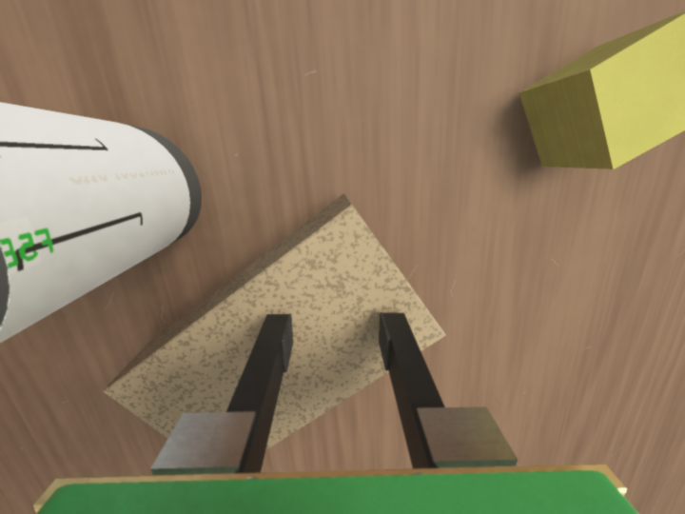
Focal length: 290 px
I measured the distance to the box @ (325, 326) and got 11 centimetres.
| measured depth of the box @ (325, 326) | 11 centimetres |
